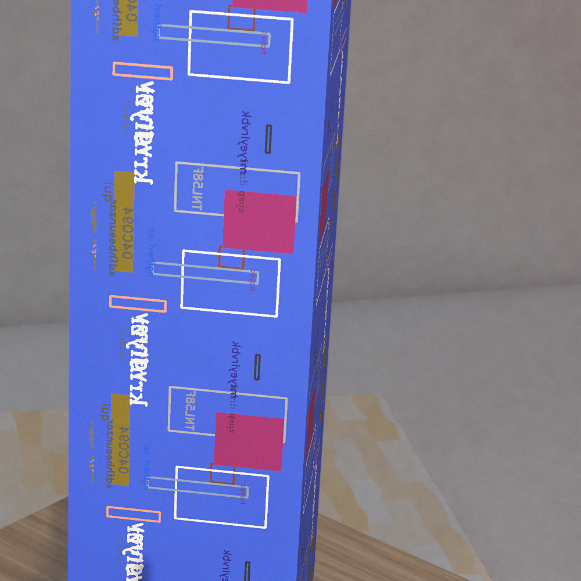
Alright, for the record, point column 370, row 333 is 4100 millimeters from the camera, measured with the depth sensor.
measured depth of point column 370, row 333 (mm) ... 4100
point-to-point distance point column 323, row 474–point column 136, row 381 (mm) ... 1311
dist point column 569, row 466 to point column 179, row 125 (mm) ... 3052
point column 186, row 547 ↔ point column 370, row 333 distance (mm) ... 3471
